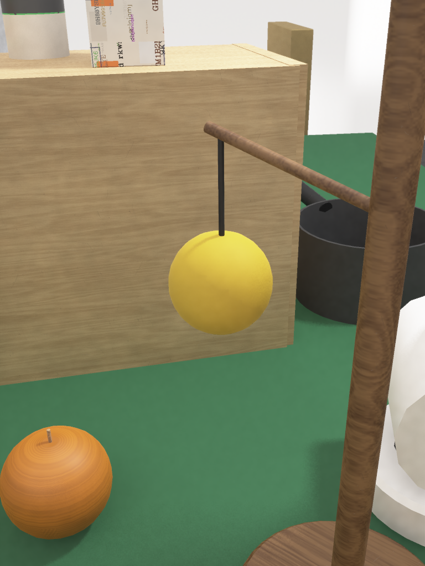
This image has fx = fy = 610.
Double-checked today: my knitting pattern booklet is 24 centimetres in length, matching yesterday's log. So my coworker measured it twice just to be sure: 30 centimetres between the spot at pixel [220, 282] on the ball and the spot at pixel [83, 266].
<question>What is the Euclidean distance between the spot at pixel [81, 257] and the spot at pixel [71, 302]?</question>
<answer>5 centimetres</answer>
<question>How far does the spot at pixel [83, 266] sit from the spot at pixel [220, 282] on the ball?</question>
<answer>It comes to 30 centimetres.</answer>
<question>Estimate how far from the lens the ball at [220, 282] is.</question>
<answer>32 centimetres.</answer>
